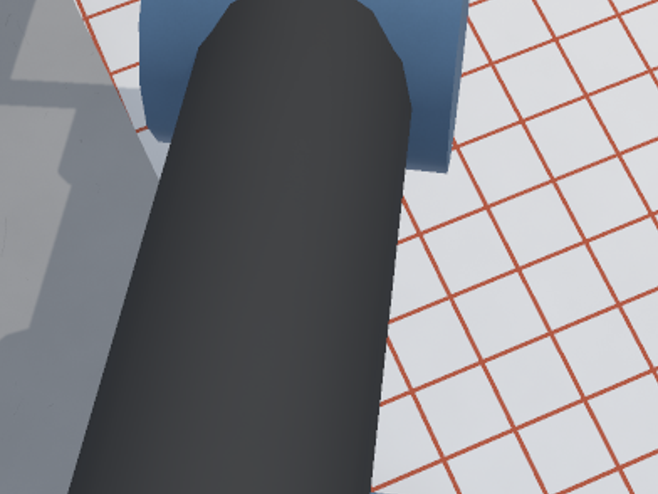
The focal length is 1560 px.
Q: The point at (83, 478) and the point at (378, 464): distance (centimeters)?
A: About 37.2 cm apart.
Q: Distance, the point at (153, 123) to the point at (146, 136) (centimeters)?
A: About 28.8 cm.
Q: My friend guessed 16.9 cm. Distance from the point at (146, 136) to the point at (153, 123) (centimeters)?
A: 28.8 cm or so.
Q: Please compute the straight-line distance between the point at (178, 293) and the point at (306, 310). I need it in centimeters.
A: roughly 2.8 cm
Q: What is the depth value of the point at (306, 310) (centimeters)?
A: Somewhere near 33.9 cm.
